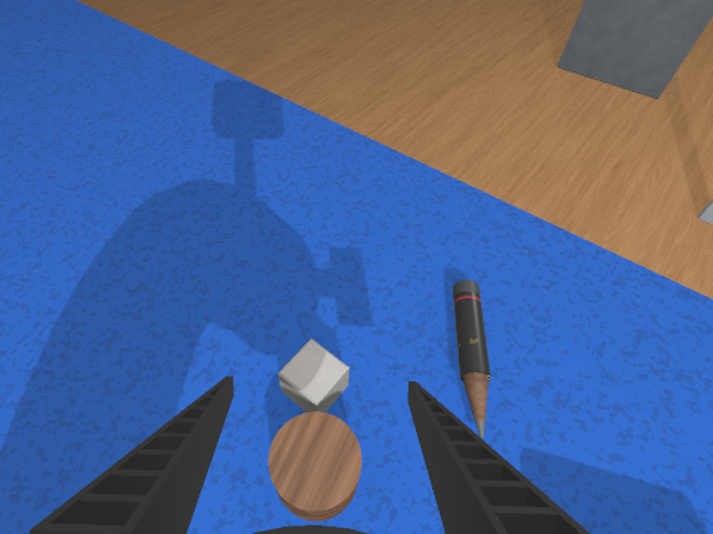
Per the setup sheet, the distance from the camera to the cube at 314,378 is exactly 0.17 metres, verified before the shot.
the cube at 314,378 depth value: 0.17 metres
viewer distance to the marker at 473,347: 0.19 metres
